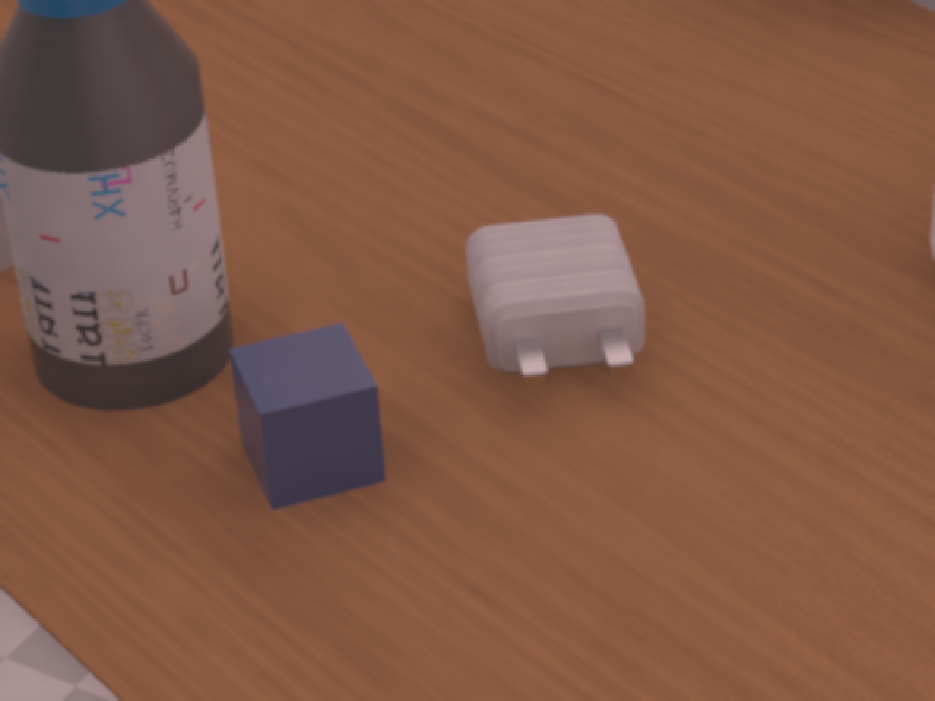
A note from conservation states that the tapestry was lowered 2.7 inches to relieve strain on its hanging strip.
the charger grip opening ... 1.7 inches
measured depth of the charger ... 23.8 inches
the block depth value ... 22.1 inches
